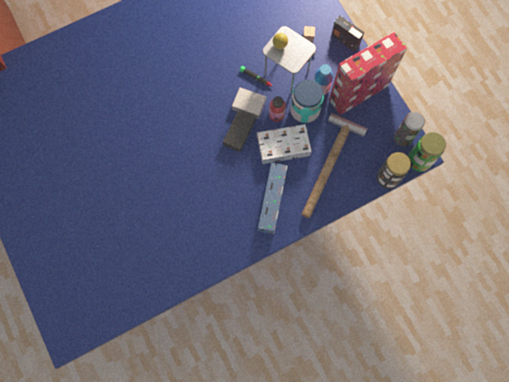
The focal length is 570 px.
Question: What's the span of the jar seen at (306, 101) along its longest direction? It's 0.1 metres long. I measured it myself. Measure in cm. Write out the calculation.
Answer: Physical span ~ 10.0 cm (as stated)
So the length is 10.0 cm.
